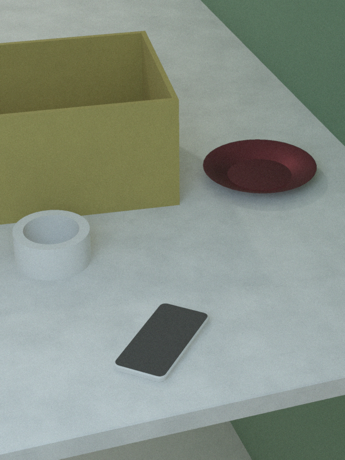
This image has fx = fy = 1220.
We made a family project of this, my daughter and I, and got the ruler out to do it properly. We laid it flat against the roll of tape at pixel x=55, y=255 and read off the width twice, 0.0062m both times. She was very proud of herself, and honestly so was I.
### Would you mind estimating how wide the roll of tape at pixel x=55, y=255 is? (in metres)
About 0.1m, going by the photo. Is 0.0062m a typo?

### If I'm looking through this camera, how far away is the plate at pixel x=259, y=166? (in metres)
Maybe 1.89m.

